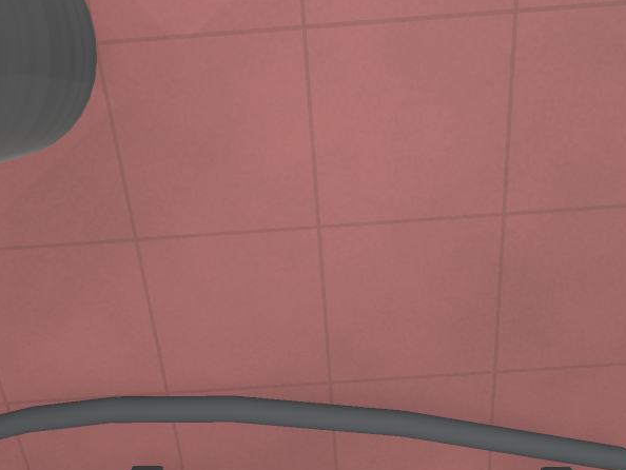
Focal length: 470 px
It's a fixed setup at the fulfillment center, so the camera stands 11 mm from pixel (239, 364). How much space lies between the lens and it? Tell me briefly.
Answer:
I think there's been a mix-up: it looks like 10.6 centimeters, not 11 mm.
